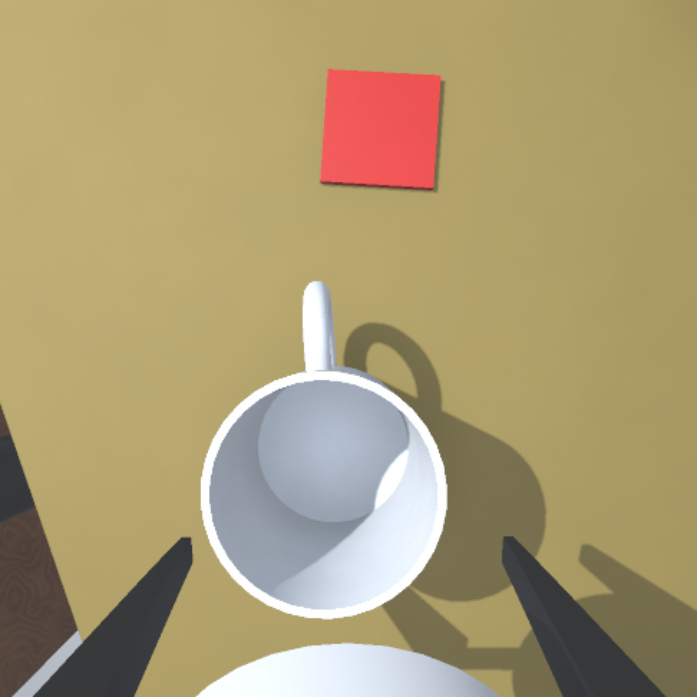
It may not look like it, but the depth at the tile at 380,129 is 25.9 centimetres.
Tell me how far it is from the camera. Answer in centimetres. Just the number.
25.9
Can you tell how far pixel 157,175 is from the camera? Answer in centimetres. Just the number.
26.3
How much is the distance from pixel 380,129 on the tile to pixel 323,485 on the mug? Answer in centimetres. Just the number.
18.7
